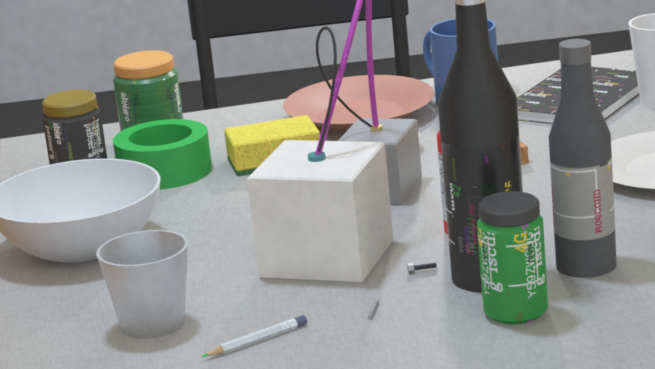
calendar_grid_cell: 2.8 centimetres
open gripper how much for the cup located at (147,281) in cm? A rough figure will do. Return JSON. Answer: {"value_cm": 8}
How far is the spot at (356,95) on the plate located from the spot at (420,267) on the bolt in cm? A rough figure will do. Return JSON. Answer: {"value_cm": 57}
